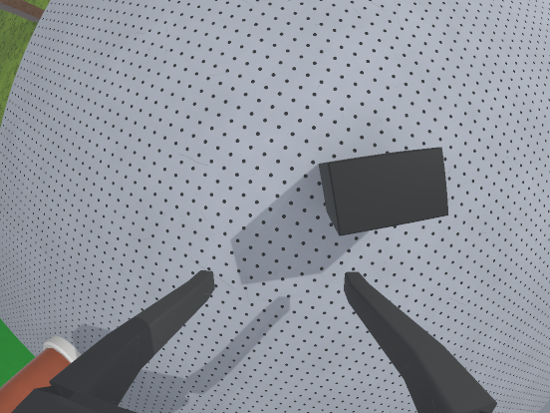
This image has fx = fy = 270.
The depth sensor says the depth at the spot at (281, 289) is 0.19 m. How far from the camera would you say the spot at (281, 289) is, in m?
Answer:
0.19 m.
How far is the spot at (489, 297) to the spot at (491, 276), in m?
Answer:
0.02 m.
